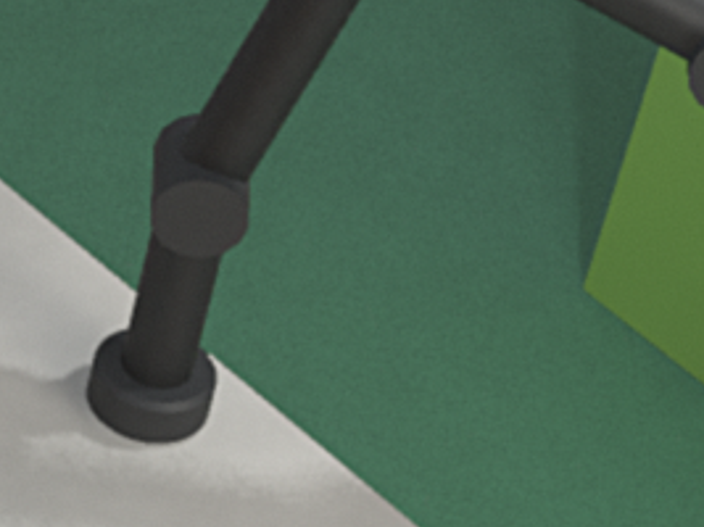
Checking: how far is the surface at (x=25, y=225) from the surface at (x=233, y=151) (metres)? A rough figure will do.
0.3

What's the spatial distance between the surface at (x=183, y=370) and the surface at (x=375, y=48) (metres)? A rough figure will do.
1.9

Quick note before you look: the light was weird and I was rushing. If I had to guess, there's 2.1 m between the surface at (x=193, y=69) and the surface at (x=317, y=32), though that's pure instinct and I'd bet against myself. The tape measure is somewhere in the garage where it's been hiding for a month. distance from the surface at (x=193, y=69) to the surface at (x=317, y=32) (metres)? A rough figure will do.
1.9

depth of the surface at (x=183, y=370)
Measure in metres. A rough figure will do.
3

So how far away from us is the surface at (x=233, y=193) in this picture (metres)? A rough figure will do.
2.9

